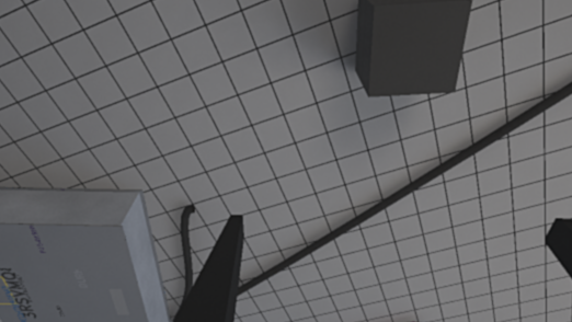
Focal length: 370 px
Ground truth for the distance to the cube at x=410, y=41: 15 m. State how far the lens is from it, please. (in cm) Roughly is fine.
15 m can't be right. It looks like about 15 cm.
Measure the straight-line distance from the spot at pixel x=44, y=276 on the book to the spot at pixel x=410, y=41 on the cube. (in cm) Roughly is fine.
approx 24 cm
